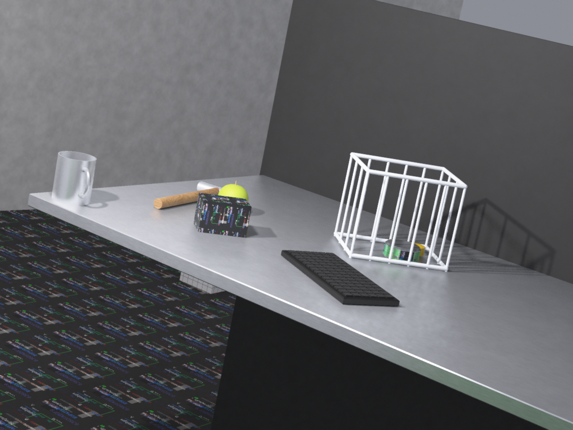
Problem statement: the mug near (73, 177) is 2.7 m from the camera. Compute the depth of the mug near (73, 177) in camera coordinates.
I'll go with the given 2.7 m.

